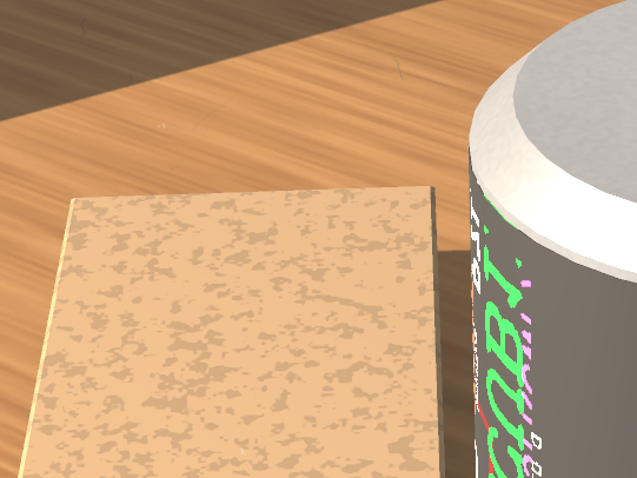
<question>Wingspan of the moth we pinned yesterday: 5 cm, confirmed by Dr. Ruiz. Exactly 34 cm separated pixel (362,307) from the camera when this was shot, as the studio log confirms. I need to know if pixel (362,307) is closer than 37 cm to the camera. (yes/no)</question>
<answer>Yes.</answer>
